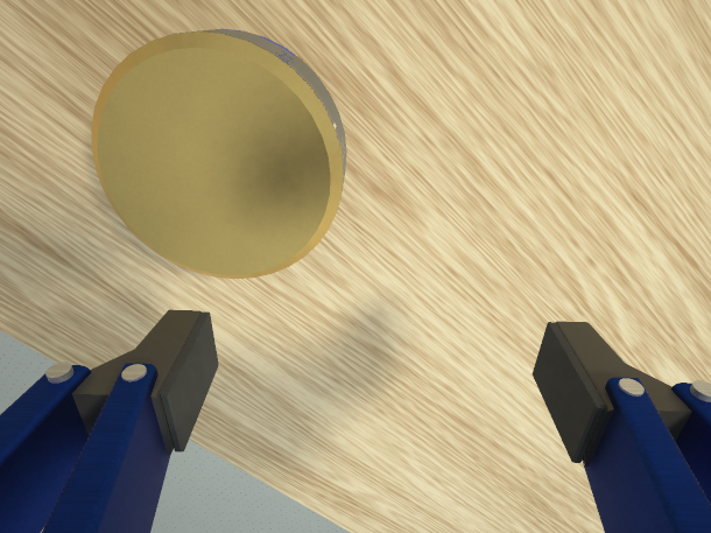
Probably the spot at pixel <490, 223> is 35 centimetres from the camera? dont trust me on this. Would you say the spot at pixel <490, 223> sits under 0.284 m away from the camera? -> yes
